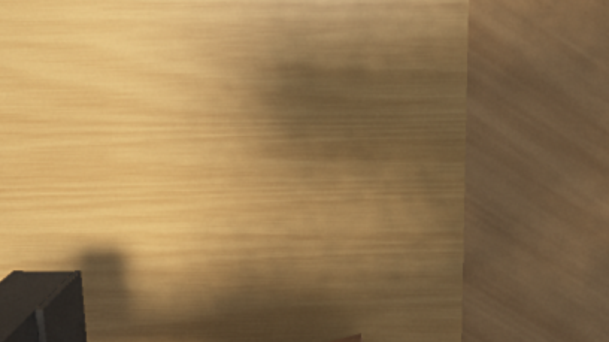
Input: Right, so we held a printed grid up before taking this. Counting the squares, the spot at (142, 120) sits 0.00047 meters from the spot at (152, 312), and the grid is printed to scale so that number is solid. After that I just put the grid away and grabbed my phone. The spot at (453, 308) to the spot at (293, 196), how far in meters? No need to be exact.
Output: 0.05 meters
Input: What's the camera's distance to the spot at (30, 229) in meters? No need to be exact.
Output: 0.17 meters
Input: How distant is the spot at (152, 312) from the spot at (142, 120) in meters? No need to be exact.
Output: It looks closer to 0.05 meters, so I'd double-check that 0.00047 meters.
